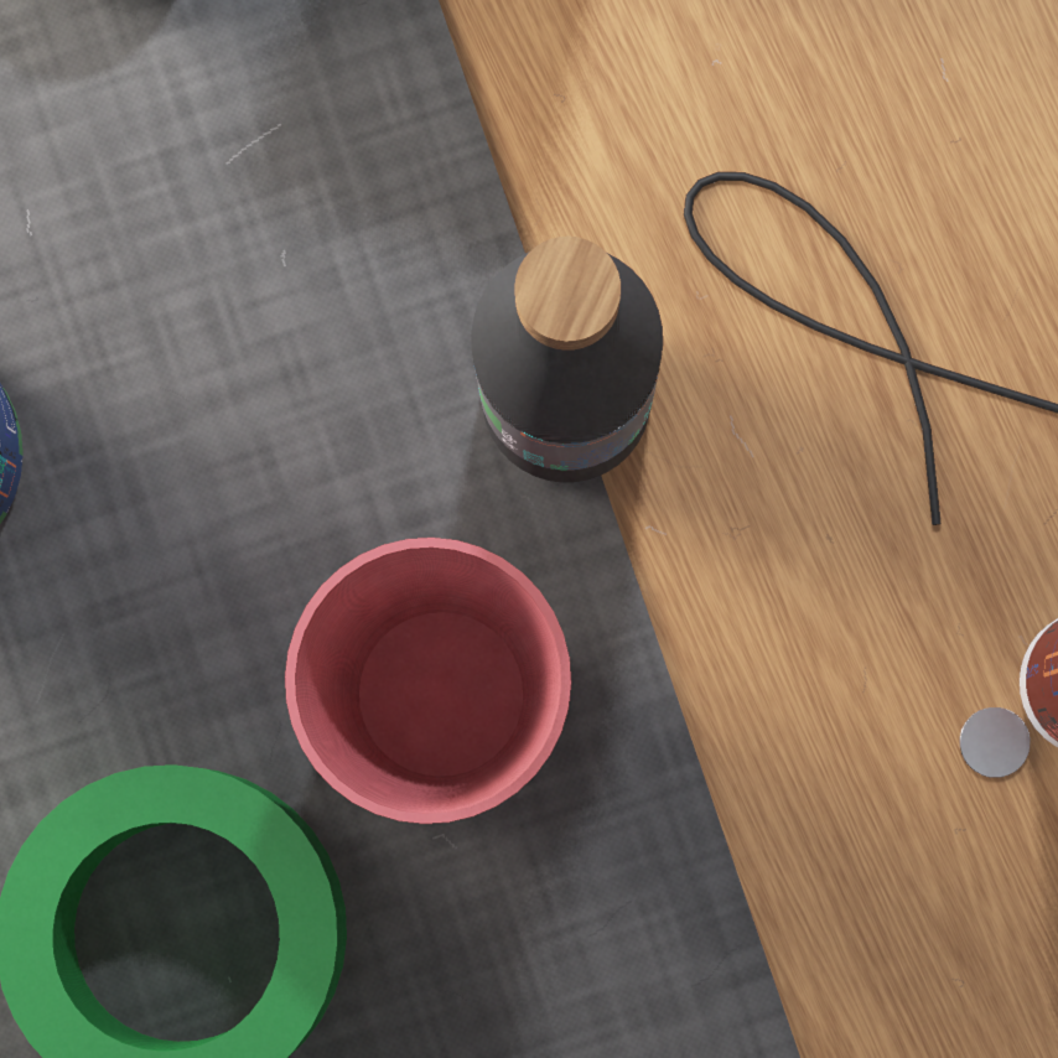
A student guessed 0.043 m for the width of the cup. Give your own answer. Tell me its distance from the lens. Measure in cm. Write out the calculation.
Actual size ≈ 9.0 cm
Endpoints: (301, 617), (554, 744)
Size in pixels = sqrt((554 - 301)^2 + (744 - 617)^2) = 283 px
Focal length ≈ 3170 px
Distance from the camera = focal length * actual size / size in pixels = 3170 * 9.0 / 283 = 100.8 cm
